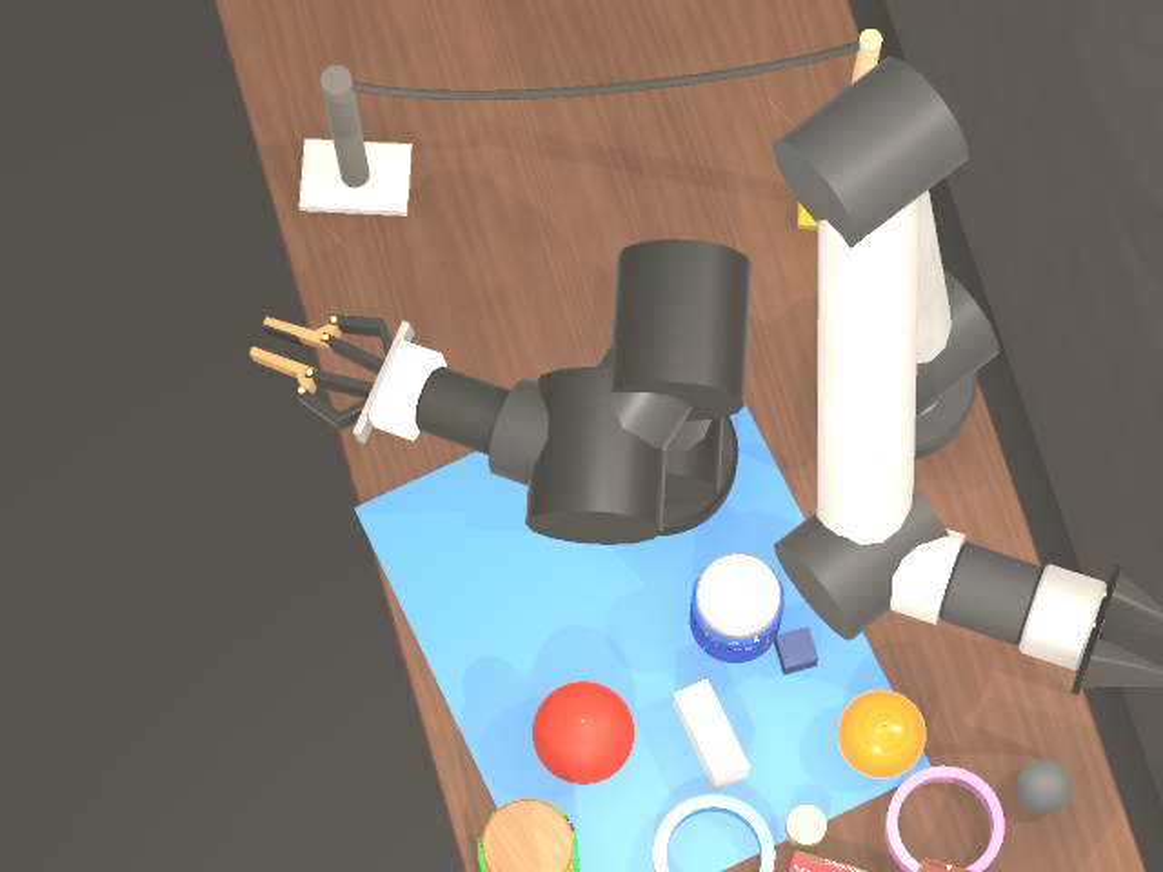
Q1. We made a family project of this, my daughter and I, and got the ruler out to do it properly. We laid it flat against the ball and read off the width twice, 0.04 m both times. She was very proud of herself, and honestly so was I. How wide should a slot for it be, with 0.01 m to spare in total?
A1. 0.05 m.

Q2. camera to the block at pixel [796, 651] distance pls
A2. About 2.62 m.

